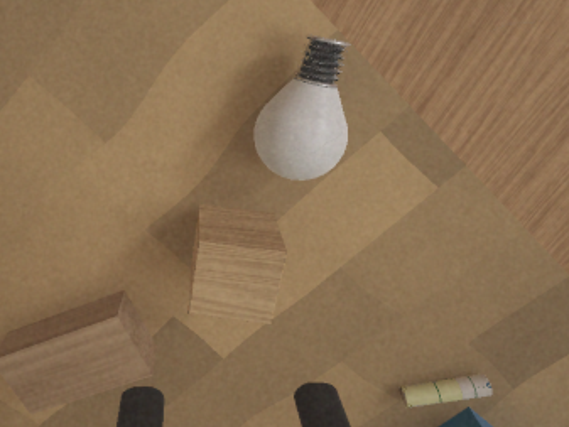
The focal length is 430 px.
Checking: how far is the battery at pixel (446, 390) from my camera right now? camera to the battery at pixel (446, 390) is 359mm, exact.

359mm.

